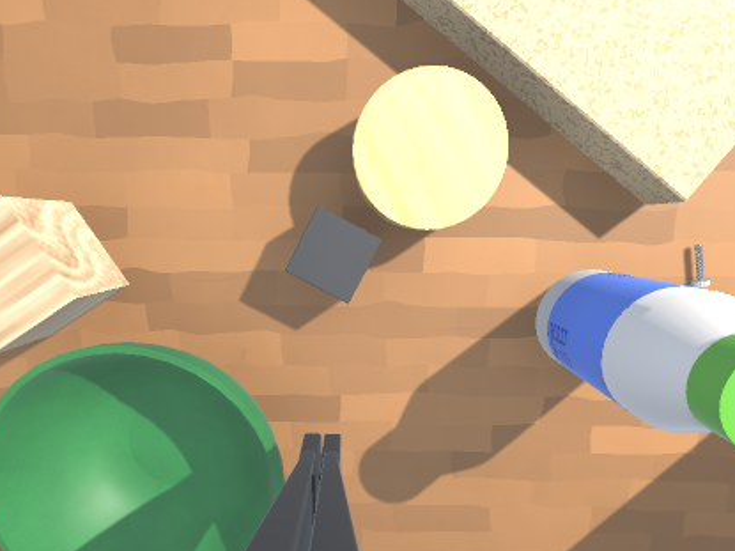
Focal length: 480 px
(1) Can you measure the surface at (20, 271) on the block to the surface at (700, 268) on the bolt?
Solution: 28.3 centimetres
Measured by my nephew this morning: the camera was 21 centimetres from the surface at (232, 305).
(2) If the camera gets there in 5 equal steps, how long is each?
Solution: 4.2 centimetres
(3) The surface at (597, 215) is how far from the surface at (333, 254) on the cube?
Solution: 11.2 centimetres
